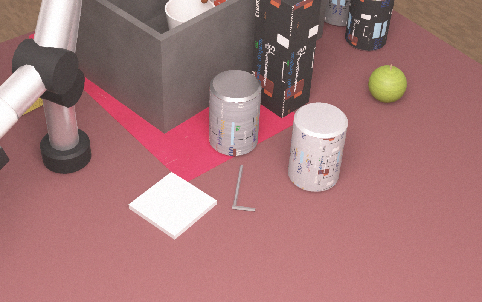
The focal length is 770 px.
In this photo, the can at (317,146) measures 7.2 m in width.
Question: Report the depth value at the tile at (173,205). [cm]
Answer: Approx. 105.8 centimeters

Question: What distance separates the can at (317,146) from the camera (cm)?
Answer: Approx. 103.5 centimeters

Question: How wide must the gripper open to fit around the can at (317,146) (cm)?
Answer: I think there's been a mix-up: it looks like 7.2 centimeters, not 7.2 m.

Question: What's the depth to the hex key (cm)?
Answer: Approx. 108.3 centimeters

